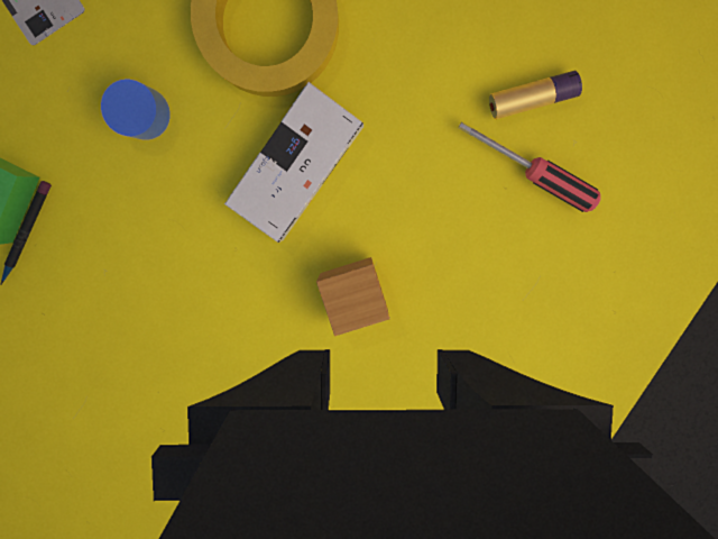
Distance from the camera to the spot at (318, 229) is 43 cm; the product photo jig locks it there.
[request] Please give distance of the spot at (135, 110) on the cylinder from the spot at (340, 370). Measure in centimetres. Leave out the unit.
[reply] 24.7
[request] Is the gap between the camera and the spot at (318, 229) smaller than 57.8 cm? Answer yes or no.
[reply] yes
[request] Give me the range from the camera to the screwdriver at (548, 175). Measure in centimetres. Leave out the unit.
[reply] 40.5
